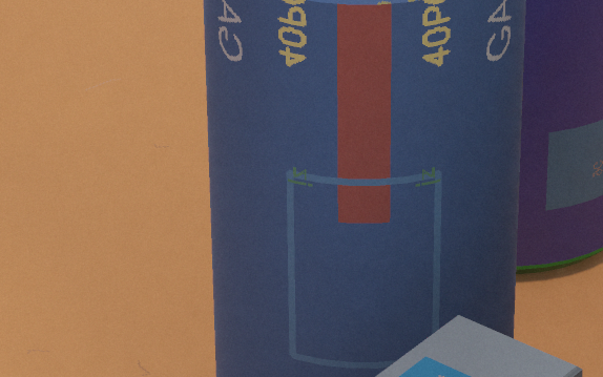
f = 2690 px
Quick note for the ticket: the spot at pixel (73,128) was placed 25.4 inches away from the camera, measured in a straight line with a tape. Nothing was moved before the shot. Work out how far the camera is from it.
From what you told me, 25.4 inches.
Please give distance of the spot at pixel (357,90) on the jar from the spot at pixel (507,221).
It comes to 1.9 inches.
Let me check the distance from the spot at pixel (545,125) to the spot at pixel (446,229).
It comes to 3.8 inches.
